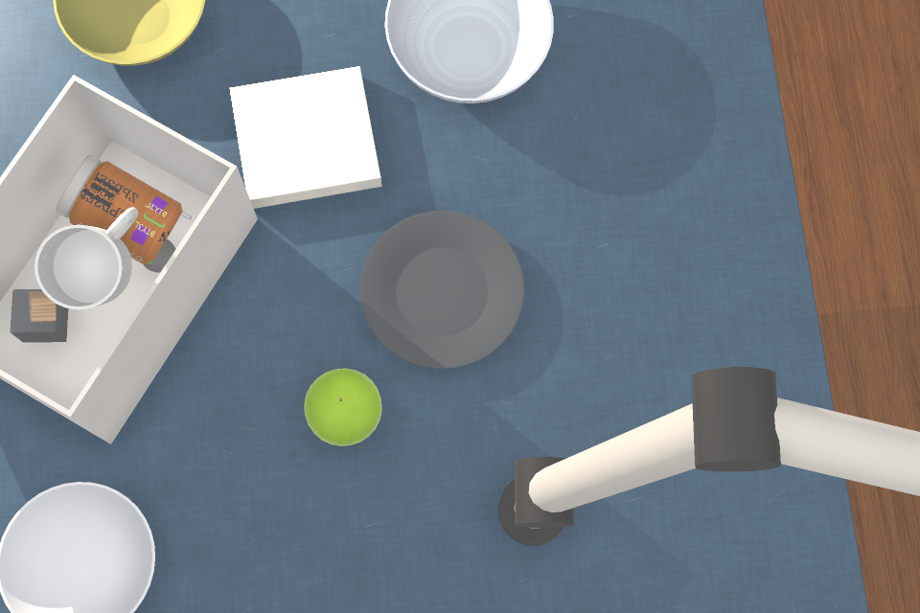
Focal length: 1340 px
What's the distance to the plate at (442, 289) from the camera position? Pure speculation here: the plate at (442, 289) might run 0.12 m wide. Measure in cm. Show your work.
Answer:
Real span ≈ 18.2 cm
Opposite edges: (360, 289), (523, 289)
Span in the image = 523 - 360 = 163 px
Depth = focal length · real span / span in the image = 1340 · 18.2 / 163 = 149.6 cm
